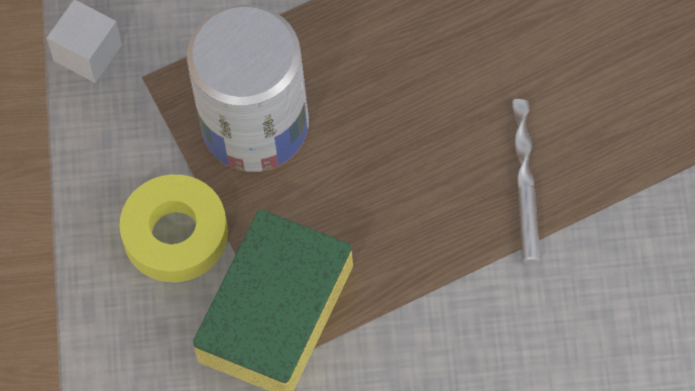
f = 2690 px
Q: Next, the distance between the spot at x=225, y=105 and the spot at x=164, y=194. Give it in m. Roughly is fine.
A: 0.1 meters.
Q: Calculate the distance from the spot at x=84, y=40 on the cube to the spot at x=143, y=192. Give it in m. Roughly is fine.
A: 0.1 meters.
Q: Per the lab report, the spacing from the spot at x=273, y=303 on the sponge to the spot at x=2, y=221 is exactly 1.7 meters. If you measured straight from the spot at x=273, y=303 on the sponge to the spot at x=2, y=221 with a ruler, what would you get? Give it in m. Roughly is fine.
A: 1.7 meters.
